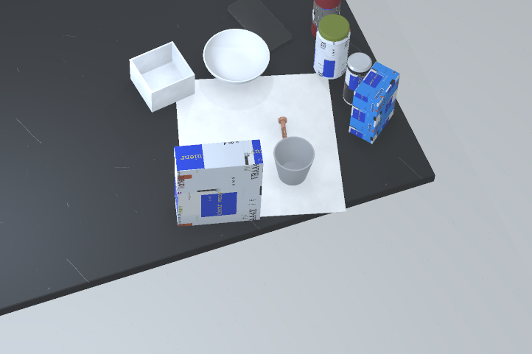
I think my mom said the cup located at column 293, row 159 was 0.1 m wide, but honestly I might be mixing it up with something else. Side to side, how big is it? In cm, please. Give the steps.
Depth ≈ 356.7 cm
Edges: (275, 160), (312, 160)
Size in pixels = 312 - 275 = 37 px
Focal length ≈ 1680 px
Actual size = depth · size in pixels / focal length = 356.7 · 37 / 1680 = 7.9 cm
